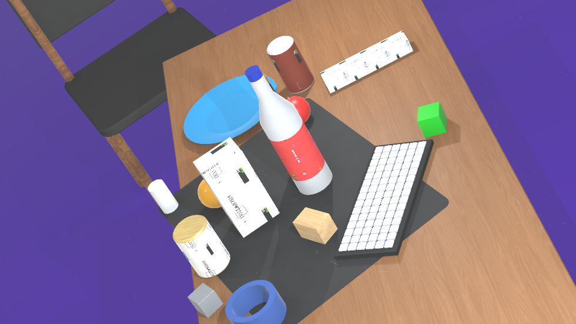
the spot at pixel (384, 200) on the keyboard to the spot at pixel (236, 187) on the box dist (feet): 1
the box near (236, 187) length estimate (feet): 0.6
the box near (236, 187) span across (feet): 0.3
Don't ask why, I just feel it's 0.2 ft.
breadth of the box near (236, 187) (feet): 0.3
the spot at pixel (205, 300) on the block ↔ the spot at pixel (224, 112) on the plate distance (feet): 2.1
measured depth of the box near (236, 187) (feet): 7.7
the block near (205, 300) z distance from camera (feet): 7.4
